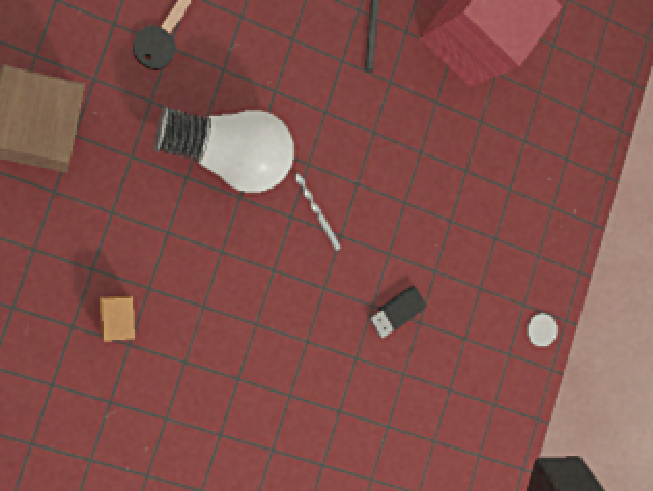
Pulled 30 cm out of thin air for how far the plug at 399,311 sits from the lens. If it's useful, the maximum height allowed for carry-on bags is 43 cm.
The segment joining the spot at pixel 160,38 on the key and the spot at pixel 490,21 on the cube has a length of 18.9 cm.
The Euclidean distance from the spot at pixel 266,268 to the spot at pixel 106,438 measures 13.5 cm.
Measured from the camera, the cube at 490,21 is 40.4 cm away.
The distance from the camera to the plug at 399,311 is 42.1 cm.
